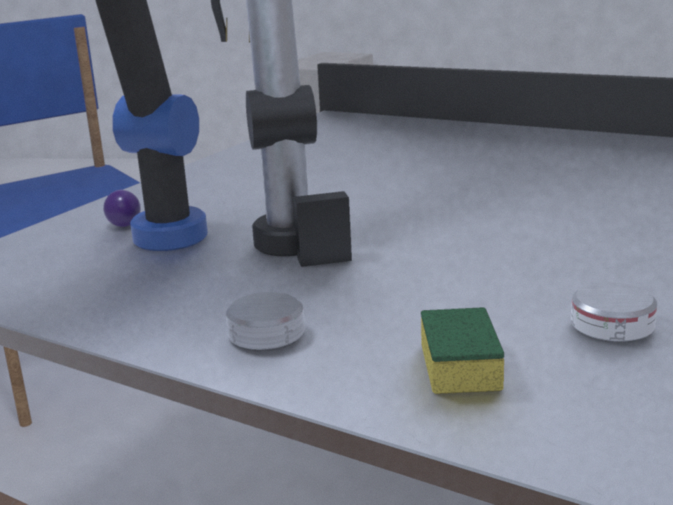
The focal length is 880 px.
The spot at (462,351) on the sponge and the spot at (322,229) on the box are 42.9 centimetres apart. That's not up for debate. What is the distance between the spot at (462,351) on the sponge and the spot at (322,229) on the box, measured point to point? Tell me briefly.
Straight line: 42.9 centimetres.
